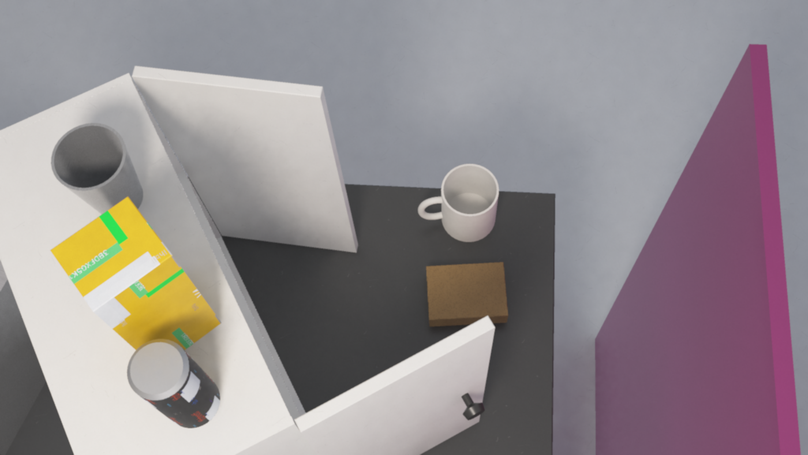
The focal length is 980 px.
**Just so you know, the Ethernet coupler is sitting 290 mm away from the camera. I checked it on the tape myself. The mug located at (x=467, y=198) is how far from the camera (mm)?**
approximately 1545 mm

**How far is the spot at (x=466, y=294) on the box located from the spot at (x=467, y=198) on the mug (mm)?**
approximately 171 mm

